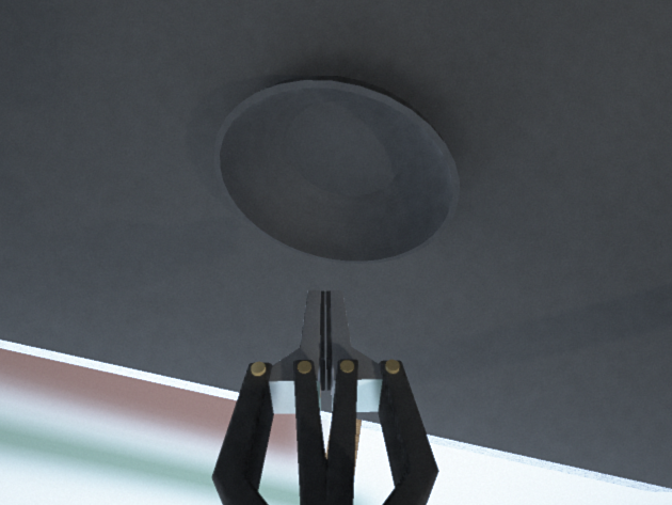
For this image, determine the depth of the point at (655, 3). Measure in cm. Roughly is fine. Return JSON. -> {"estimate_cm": 13}
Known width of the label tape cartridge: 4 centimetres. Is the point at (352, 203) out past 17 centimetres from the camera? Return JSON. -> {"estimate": true}
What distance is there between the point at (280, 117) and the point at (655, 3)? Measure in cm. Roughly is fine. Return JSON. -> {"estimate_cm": 15}
